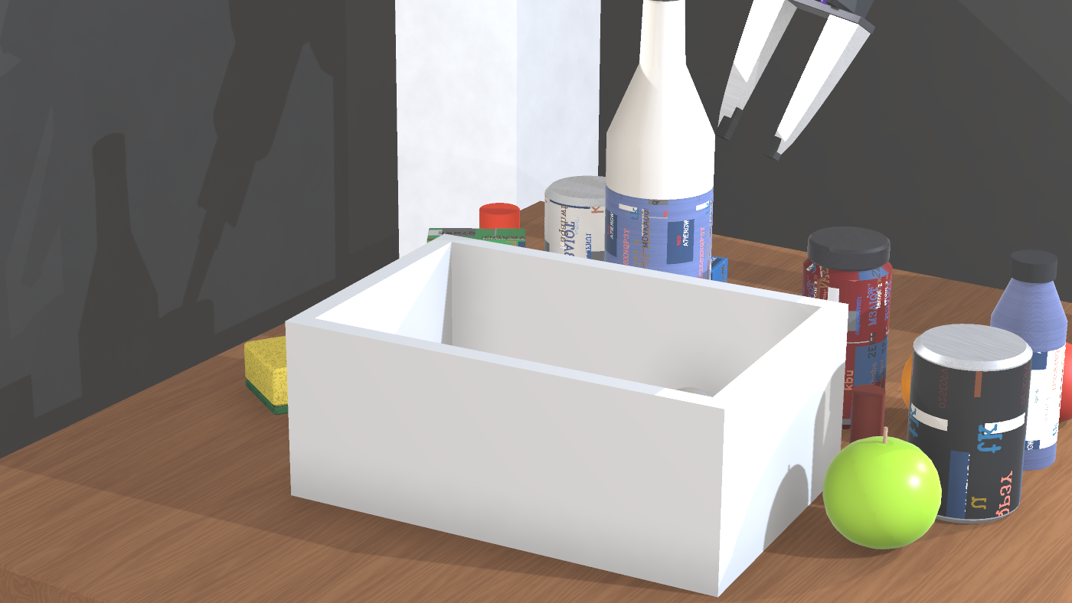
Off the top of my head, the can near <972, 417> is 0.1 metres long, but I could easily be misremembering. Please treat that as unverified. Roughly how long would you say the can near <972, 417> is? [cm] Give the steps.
Distance ≈ 146.0 cm
Edge pixels: (959, 523), (974, 324)
Size in the image = √((974 - 959)² + (523 - 324)²) = 200 px
Focal length ≈ 2310 px
Actual size = distance × size in the image / focal length = 146.0 × 200 / 2310 = 12.6 cm
